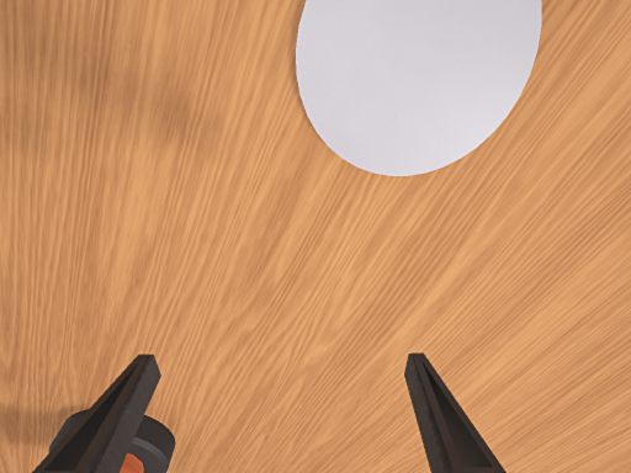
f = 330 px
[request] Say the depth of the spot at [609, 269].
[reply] 19.7 centimeters.
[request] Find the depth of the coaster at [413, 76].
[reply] 13.6 centimeters.
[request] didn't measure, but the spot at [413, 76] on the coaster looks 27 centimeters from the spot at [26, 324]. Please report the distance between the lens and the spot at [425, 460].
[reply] 31.2 centimeters.
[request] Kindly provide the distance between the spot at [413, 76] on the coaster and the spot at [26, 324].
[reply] 26.3 centimeters.
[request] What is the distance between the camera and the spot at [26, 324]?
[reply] 20.8 centimeters.
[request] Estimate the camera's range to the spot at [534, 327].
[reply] 22.1 centimeters.
